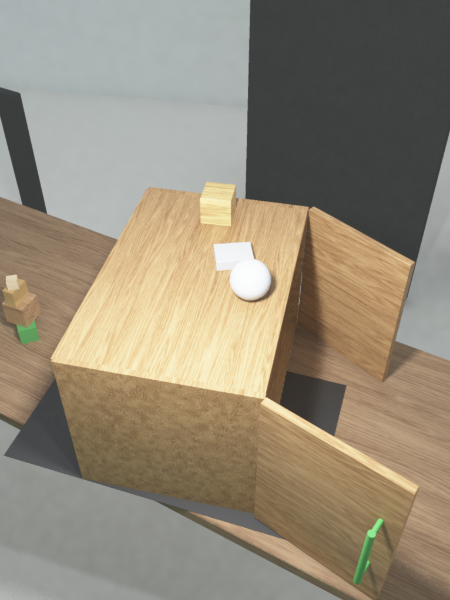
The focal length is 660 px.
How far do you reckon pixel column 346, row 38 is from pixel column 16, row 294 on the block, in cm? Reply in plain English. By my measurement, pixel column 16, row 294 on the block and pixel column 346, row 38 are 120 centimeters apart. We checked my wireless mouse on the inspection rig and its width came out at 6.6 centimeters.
Based on your figure, 120 centimeters.
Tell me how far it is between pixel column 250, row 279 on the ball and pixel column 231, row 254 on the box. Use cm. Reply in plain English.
I get 9.6 centimeters.
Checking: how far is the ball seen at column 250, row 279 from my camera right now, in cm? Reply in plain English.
The camera is 84.8 centimeters from the ball seen at column 250, row 279.
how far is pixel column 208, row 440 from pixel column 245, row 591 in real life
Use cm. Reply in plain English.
Straight line: 88 centimeters.
